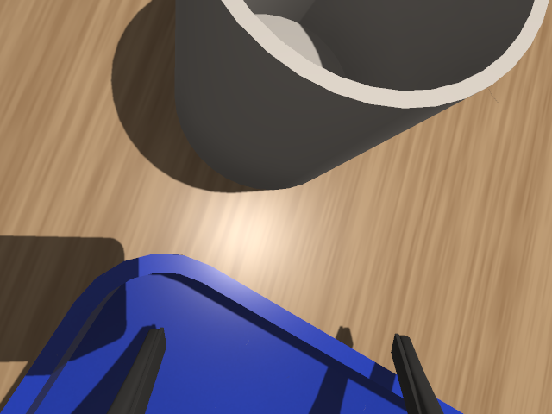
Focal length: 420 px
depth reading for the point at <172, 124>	0.153 metres
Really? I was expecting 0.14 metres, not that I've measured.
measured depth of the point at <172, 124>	0.153 metres
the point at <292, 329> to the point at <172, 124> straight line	0.084 metres
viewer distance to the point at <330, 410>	0.153 metres
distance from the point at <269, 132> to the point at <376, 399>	0.117 metres
